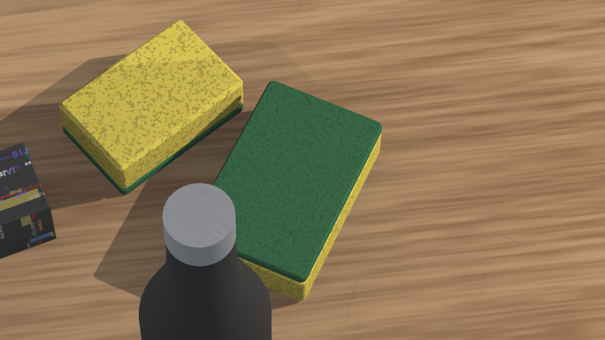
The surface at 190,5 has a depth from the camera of 1.15 m.
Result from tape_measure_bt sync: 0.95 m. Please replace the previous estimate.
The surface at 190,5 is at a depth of 0.95 m.
